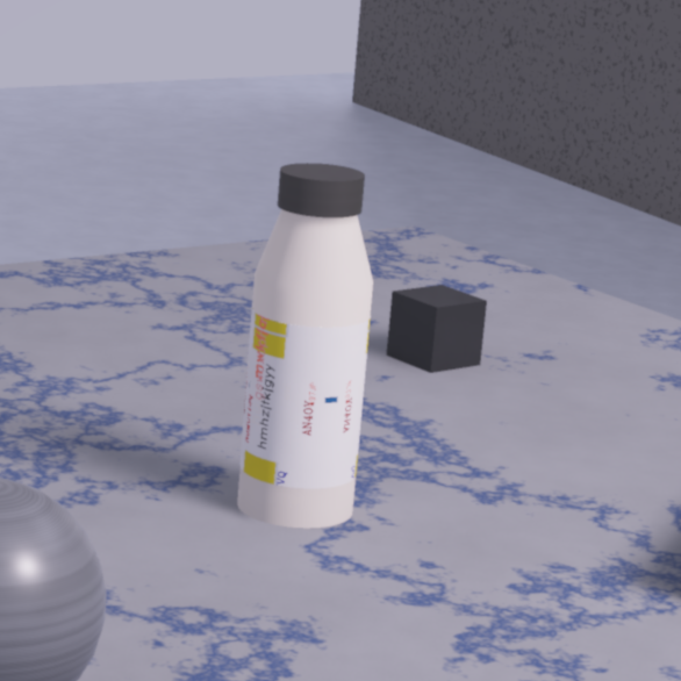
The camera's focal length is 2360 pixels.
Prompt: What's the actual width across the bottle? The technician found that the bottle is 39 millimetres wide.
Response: 39 millimetres

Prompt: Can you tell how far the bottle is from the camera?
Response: approximately 783 millimetres

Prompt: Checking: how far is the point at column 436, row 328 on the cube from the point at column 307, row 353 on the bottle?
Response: approximately 213 millimetres

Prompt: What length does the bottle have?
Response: approximately 123 millimetres

